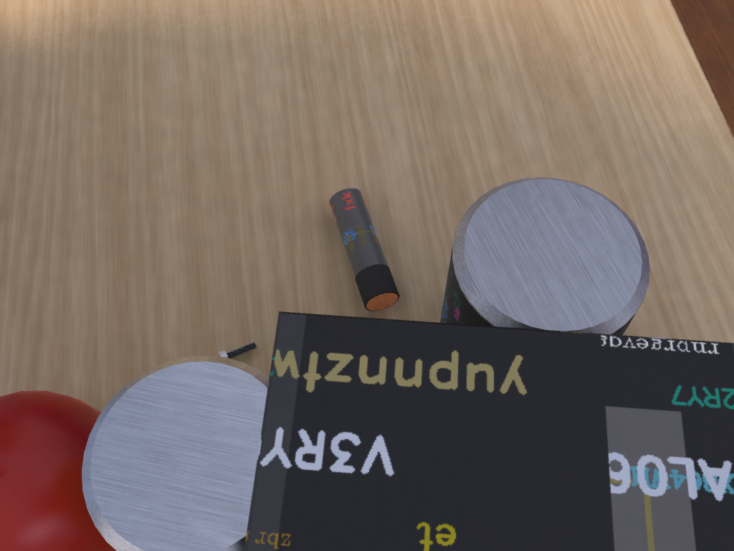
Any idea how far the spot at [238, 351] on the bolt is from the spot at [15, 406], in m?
0.112 m.

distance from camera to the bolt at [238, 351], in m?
0.41 m.

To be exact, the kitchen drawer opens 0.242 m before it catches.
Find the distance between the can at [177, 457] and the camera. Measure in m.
0.277 m.

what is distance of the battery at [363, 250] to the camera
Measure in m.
0.423 m.

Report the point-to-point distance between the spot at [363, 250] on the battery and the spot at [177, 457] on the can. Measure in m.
0.174 m.

